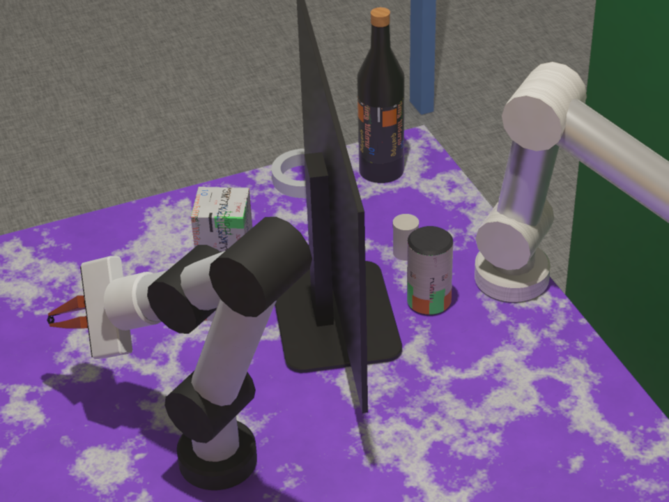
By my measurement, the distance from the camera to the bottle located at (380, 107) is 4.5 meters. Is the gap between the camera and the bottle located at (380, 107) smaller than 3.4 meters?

No

